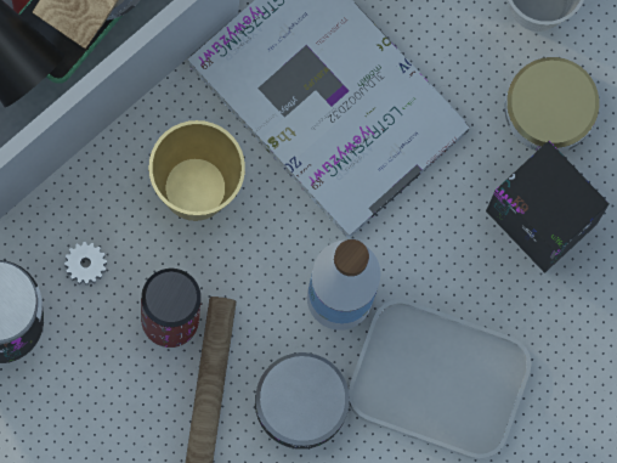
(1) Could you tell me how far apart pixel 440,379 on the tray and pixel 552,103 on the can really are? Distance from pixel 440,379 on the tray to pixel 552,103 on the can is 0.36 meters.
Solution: 0.36 meters
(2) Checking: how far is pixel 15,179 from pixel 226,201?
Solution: roughly 0.25 meters
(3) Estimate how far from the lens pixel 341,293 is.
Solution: roughly 5.19 meters
